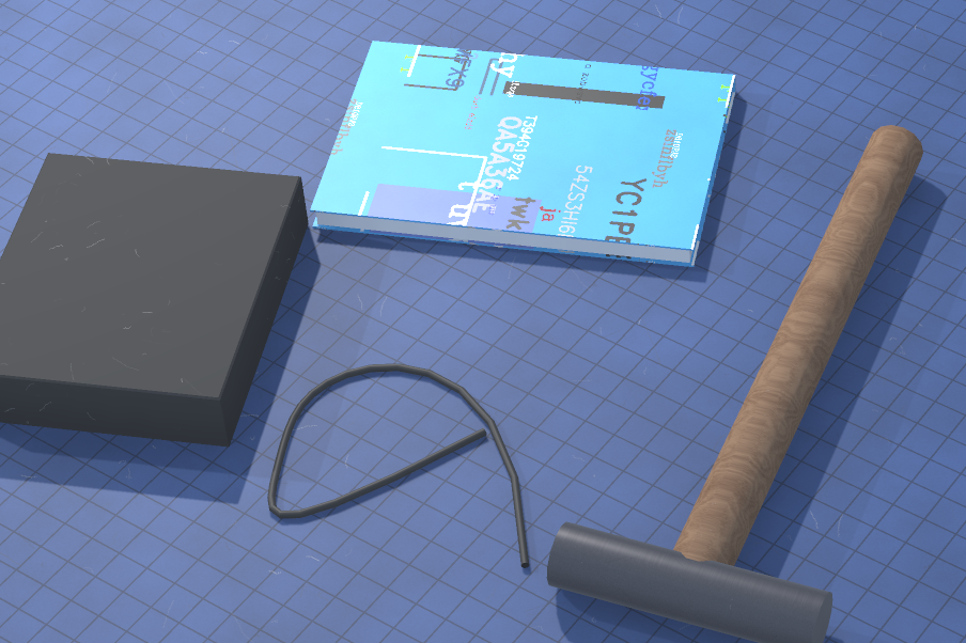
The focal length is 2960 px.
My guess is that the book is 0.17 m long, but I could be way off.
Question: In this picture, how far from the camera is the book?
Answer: ~1.35 m

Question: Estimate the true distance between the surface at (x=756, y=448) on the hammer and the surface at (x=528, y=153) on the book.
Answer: ~0.22 m

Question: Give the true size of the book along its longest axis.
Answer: ~0.18 m

